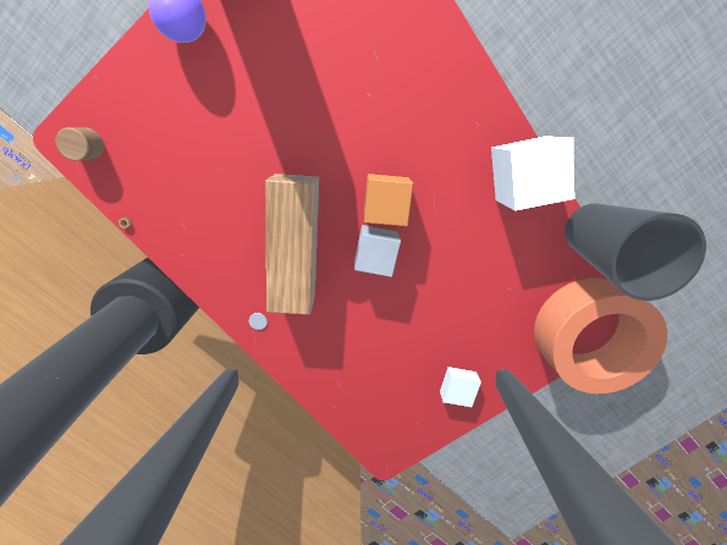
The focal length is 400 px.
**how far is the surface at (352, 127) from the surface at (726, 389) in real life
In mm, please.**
541 mm.

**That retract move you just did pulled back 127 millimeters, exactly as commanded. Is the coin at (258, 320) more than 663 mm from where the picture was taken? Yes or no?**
No.

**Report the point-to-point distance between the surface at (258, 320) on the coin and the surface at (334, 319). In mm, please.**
84 mm.

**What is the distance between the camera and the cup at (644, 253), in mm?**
372 mm.

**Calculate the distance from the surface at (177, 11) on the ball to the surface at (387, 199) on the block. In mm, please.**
222 mm.

